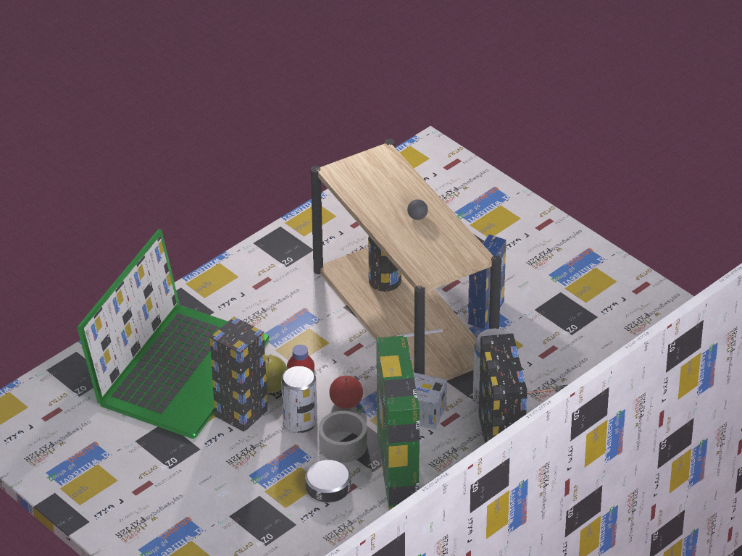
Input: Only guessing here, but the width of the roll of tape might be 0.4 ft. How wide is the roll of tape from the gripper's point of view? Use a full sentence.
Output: In reality, the roll of tape is 0.3 ft wide.
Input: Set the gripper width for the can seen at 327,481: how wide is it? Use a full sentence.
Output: The span of the can seen at 327,481 from edge to edge is 0.3 ft.
